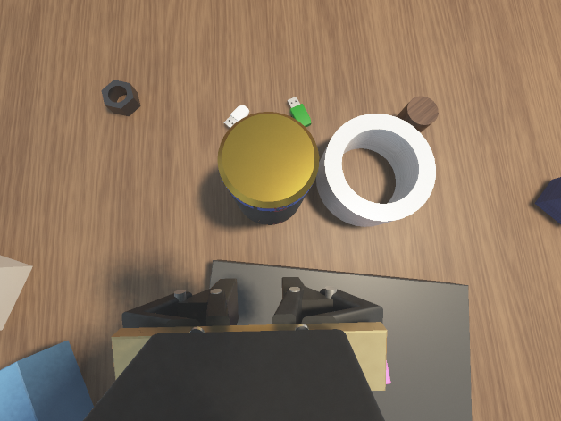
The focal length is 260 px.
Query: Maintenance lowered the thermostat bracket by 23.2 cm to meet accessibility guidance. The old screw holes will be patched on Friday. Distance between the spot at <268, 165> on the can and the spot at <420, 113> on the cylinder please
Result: 19.4 cm
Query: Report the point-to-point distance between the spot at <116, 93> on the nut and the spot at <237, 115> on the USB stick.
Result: 14.2 cm
